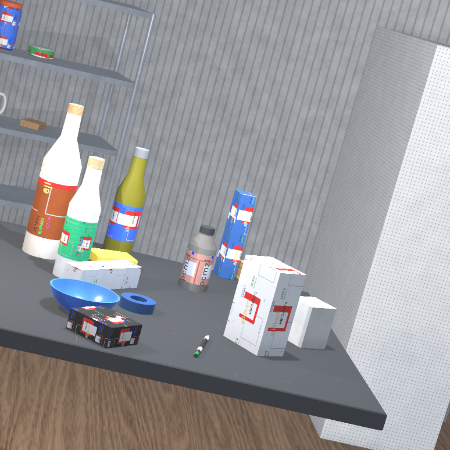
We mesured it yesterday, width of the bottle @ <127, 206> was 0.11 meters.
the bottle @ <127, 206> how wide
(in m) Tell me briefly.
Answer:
0.11 meters, going by the figure you gave.
